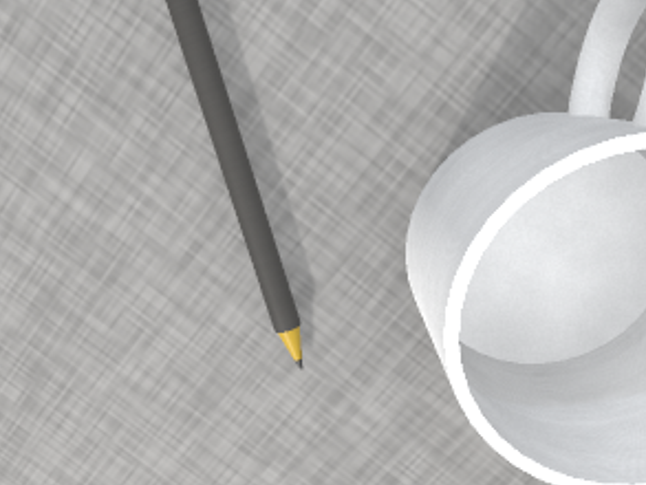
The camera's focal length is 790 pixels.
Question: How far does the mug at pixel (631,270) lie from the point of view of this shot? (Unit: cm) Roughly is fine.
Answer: 25 centimeters

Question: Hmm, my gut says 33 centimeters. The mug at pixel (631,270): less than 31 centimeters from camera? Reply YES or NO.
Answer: YES

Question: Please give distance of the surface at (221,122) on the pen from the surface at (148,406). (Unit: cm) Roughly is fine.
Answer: 10 centimeters

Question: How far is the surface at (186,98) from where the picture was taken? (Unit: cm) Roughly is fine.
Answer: 24 centimeters

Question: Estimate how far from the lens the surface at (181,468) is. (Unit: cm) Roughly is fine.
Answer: 27 centimeters

